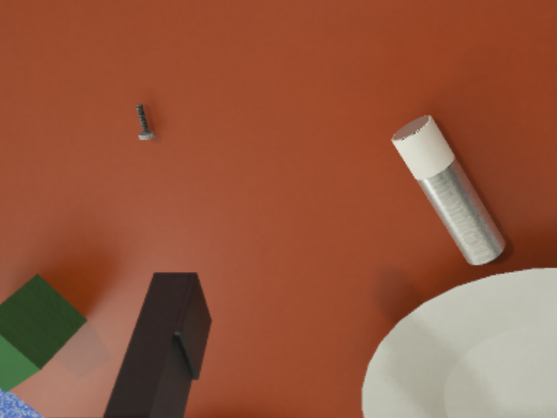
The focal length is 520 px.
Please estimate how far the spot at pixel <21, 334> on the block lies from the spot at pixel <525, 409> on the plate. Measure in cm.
27.3

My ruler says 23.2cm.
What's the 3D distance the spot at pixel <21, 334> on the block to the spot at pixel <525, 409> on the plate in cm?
23.2

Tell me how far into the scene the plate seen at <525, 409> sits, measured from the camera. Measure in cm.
22.1

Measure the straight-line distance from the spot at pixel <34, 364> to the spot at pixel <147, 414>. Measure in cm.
18.7

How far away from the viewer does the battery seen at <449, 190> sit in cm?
17

